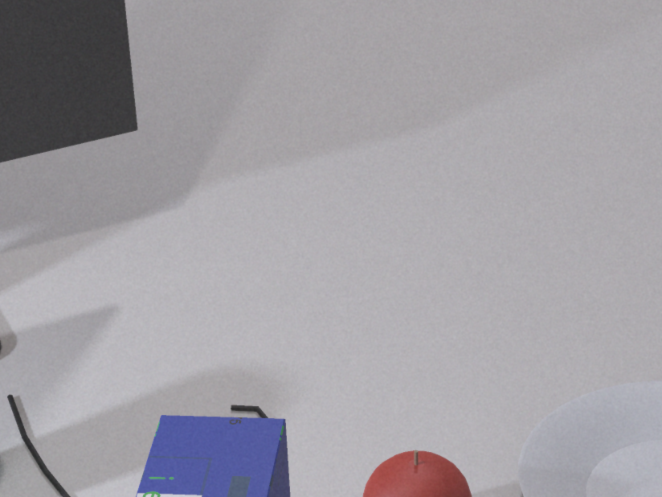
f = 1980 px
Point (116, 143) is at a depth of 1806mm.
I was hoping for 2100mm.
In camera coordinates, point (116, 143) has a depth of 1806mm.
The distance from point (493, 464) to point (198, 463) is 357mm.
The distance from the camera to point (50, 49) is 1493mm.
